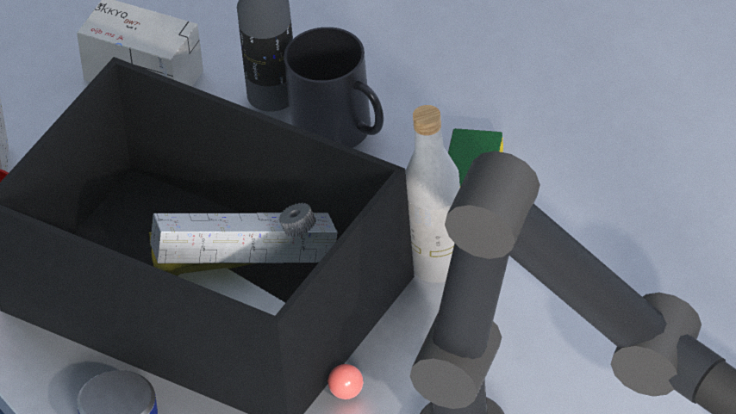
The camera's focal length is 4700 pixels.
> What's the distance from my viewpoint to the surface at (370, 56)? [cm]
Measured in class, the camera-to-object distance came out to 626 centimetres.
626 centimetres
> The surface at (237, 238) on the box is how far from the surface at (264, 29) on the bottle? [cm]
36 centimetres
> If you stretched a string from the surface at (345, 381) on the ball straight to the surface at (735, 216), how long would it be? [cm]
58 centimetres
